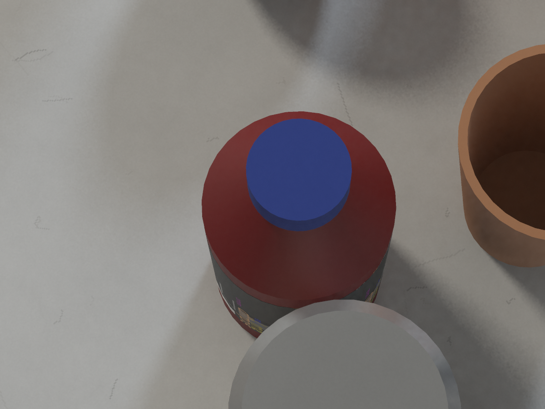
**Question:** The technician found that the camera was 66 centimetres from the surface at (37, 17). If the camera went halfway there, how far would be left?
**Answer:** 33 centimetres

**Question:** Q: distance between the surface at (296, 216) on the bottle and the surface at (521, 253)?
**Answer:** 12.8 centimetres

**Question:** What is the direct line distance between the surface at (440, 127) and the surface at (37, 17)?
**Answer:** 16.3 centimetres

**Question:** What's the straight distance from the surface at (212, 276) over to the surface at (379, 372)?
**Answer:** 15 centimetres

